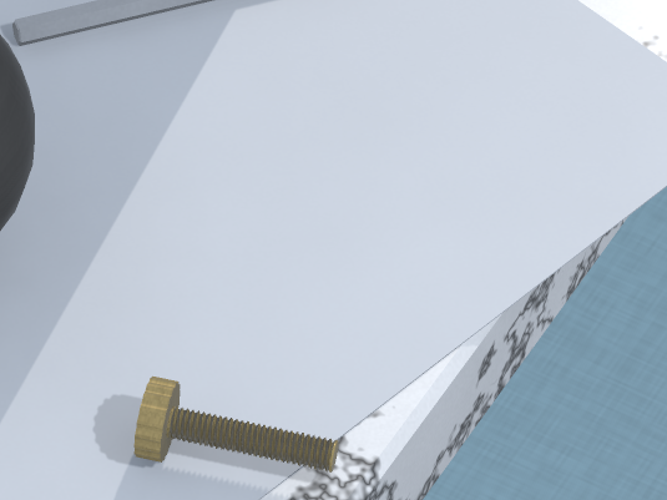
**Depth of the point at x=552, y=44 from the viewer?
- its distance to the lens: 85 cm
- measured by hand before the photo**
It's 85 cm, as stated.

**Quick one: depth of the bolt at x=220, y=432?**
Depth: 77.2 cm.

